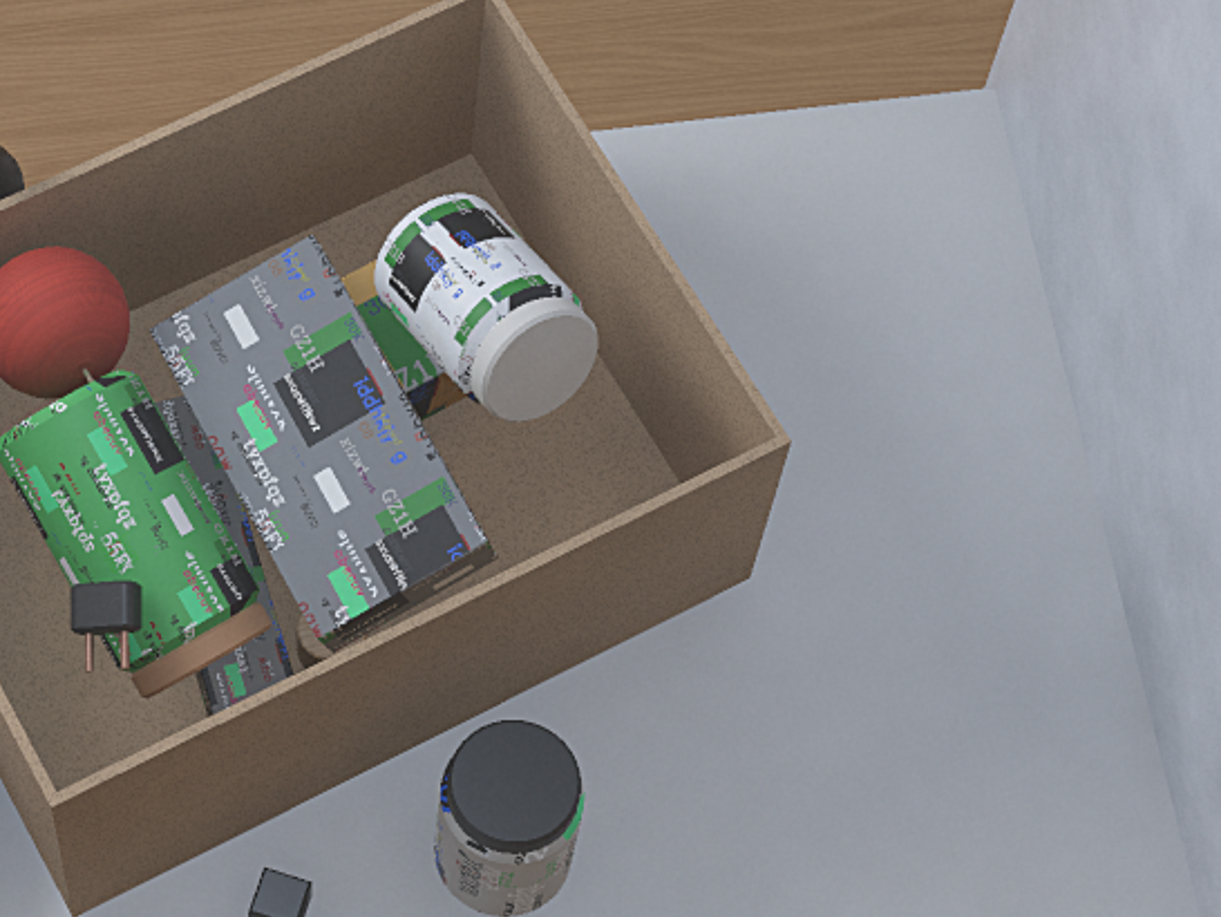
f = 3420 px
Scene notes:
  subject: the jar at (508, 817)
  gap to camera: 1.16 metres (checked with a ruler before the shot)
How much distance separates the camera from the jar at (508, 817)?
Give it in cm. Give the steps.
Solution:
Distance from the camera = 116.0 cm, as given
Answer: 116.0 cm
